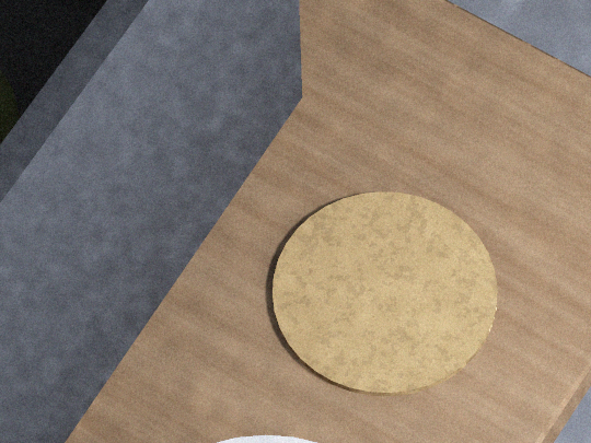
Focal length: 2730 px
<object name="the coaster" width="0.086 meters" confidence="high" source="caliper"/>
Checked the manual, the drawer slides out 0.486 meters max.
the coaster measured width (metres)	0.086
